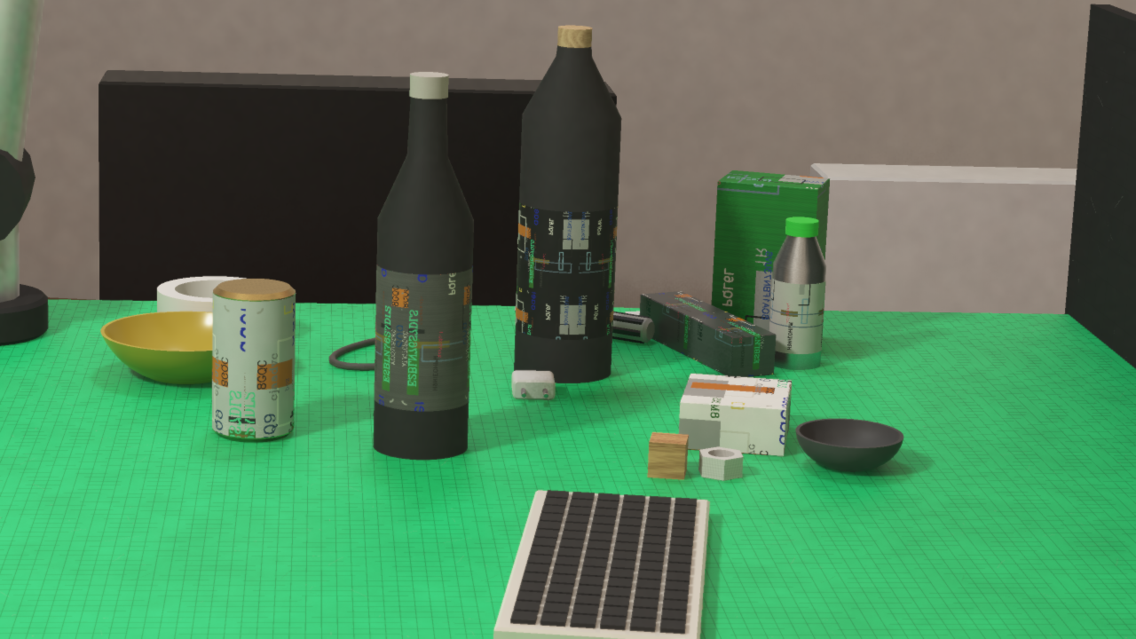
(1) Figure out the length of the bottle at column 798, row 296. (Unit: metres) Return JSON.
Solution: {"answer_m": 0.14}
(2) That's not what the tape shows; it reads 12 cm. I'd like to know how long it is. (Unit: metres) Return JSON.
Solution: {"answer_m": 0.12}
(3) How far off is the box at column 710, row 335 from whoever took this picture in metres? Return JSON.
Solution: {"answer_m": 2.01}
